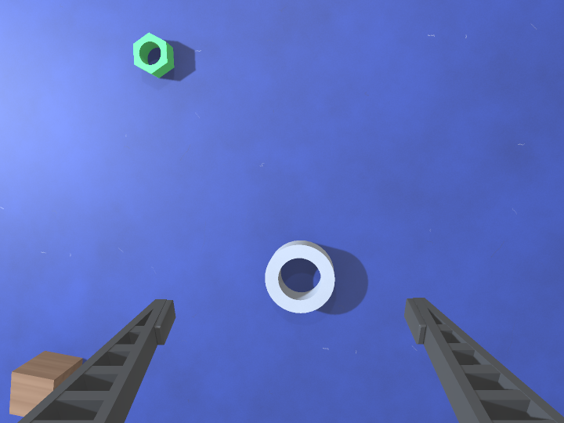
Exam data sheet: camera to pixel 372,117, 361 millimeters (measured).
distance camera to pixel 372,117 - 361 millimeters
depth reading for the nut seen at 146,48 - 369 millimeters
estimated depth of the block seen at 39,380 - 375 millimeters
